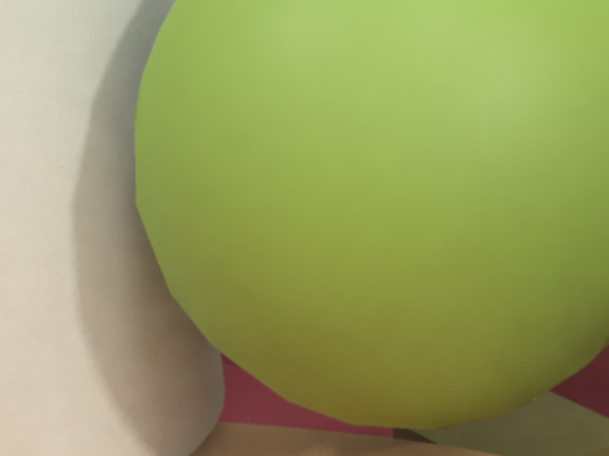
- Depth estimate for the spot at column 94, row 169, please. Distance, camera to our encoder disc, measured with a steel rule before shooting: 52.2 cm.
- 26.6 cm
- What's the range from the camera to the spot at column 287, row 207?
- 23.1 cm
